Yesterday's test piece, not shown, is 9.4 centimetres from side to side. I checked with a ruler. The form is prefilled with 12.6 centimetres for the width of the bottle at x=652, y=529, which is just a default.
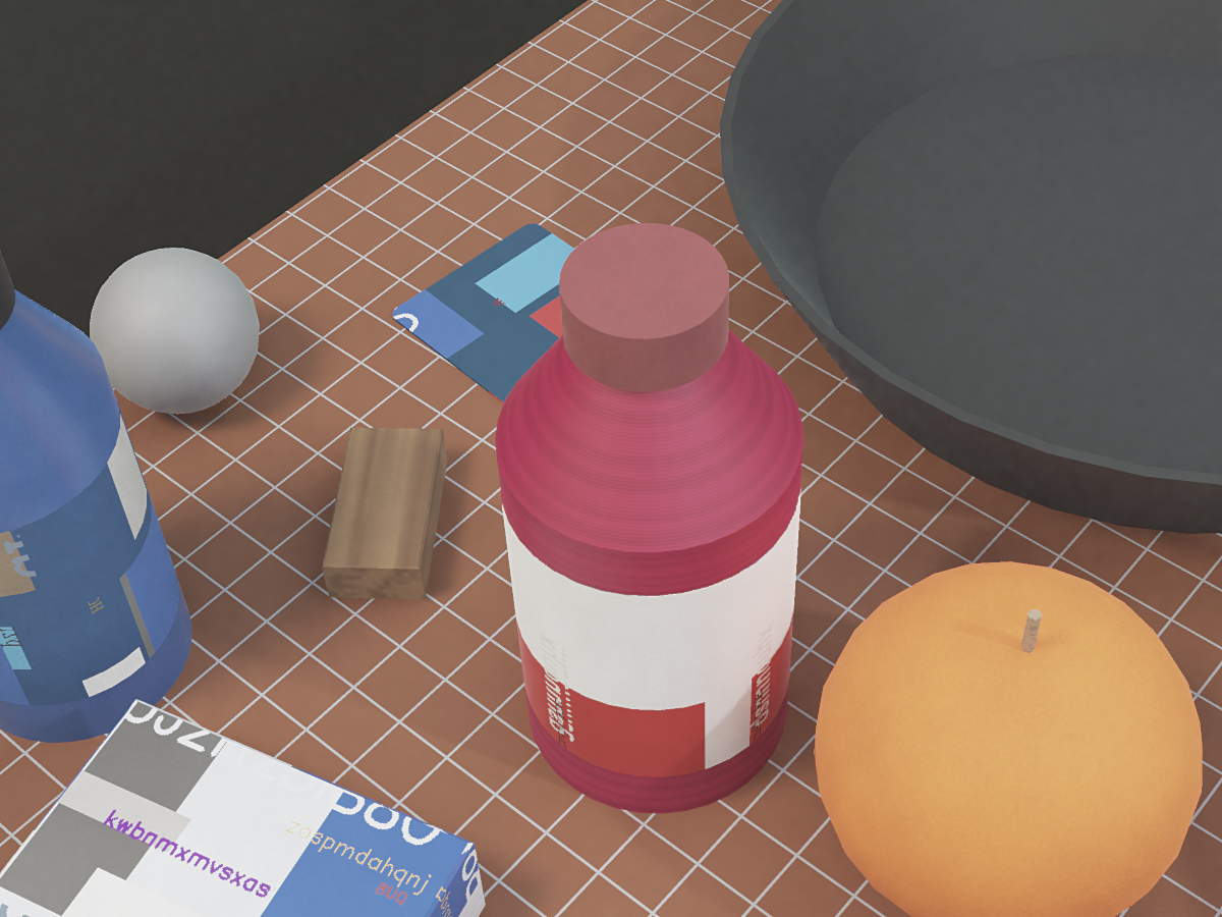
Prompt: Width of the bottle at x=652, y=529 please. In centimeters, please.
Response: 5.7 cm

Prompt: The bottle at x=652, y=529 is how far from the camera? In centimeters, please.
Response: 33.4 cm

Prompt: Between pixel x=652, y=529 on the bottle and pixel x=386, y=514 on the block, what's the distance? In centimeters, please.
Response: 12.8 cm

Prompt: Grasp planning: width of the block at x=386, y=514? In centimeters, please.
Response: 2.5 cm

